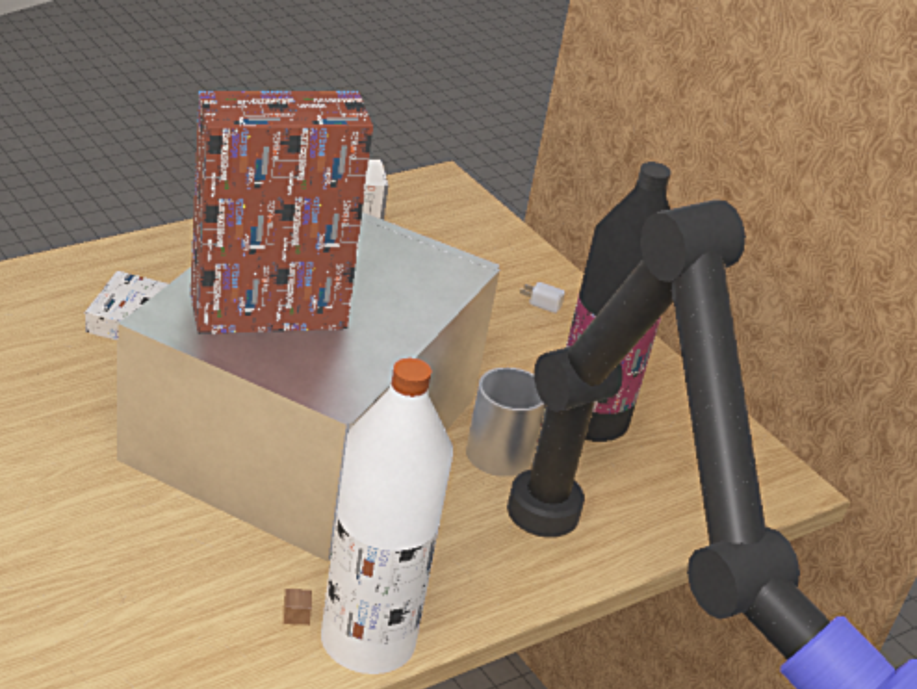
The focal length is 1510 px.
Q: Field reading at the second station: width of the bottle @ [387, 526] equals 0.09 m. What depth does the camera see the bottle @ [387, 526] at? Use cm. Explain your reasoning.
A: Physical size ≈ 9.0 cm (your figure)
Endpoints: (338, 505), (438, 525)
Apparent size = √((438 − 338)² + (525 − 505)²) = 102 px
Depth = focal length × physical size ÷ apparent size = 1510 × 9.0 ÷ 102 = 133.2 cm
